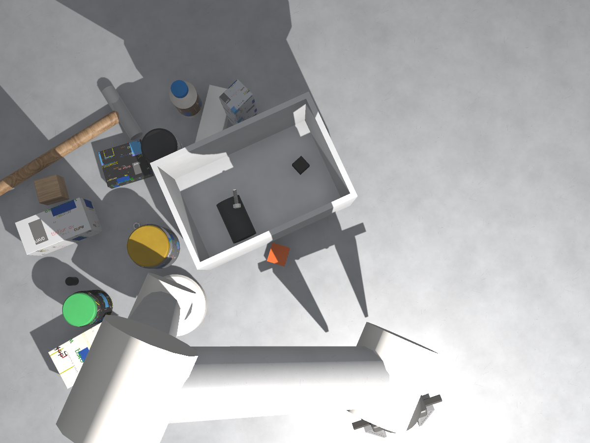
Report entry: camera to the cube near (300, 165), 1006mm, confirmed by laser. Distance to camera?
1006mm.
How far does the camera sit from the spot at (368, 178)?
1026mm.
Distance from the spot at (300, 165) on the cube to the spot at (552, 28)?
445mm.
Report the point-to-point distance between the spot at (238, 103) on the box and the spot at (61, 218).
309mm.
